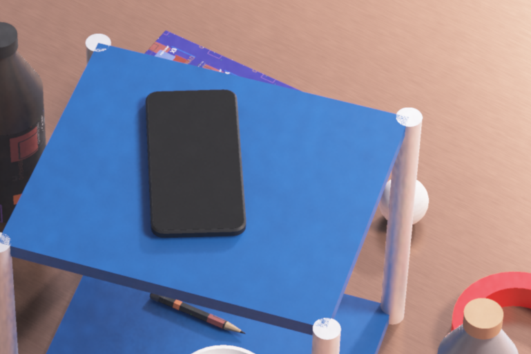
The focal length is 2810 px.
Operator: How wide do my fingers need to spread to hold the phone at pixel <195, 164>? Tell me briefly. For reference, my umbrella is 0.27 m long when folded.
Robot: It's about 0.07 m across.
